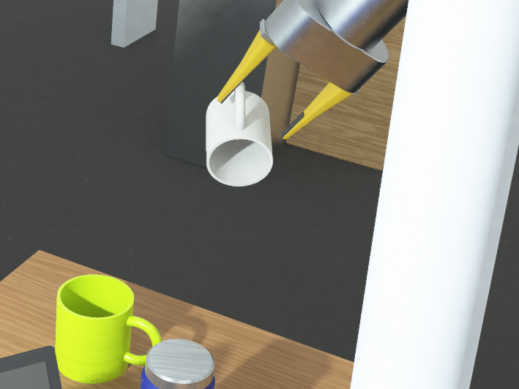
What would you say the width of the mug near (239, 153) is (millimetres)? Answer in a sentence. That'd be about 66 millimeters.
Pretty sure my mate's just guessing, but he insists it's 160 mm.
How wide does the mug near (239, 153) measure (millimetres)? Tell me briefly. 66 millimeters wide.
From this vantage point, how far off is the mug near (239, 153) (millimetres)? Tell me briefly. Maybe 1009 millimeters.
